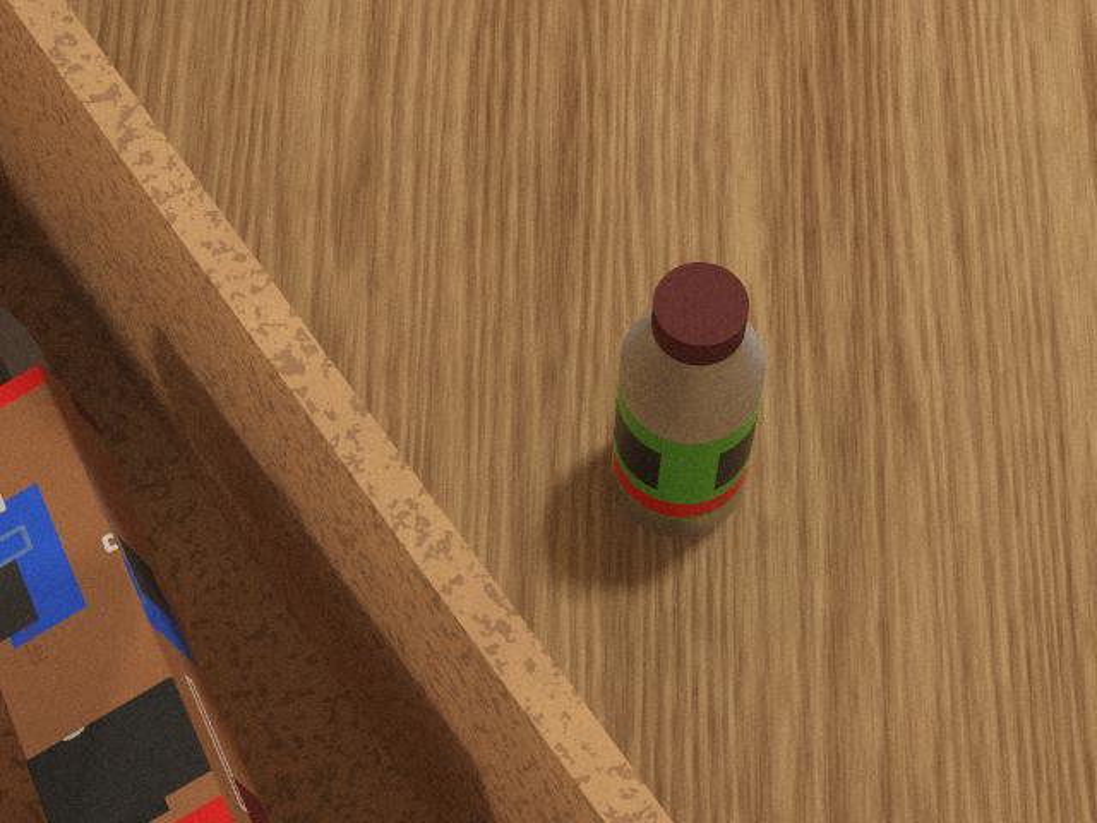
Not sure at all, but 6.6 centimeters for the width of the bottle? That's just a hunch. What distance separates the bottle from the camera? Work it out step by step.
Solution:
Physical span: about 4.6 cm
Edges: (618, 393), (758, 406)
Apparent span = sqrt((758 - 618)^2 + (406 - 393)^2) = 141 px
Focal length: about 2500 px
Depth = focal length * physical span / apparent span = 2500 * 4.6 / 141 = 81.6 cm
